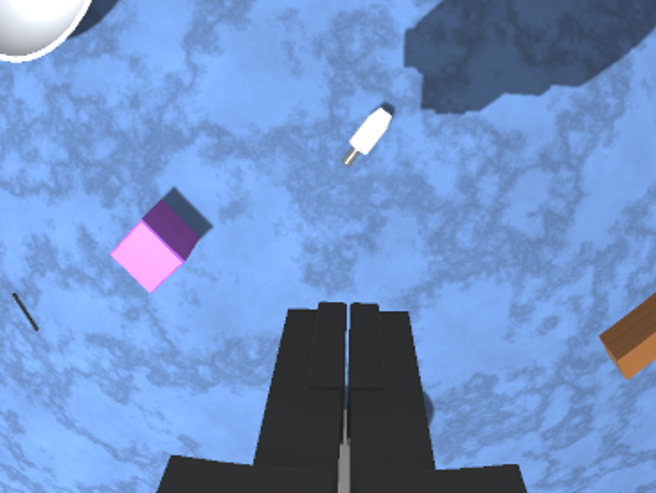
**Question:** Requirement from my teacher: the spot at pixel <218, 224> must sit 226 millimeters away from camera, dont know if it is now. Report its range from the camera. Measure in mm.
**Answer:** 257 millimeters

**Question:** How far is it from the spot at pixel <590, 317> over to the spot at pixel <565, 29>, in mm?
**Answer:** 194 millimeters

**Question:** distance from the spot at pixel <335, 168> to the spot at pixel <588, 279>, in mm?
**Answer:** 183 millimeters

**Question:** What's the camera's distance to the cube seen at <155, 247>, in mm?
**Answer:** 229 millimeters

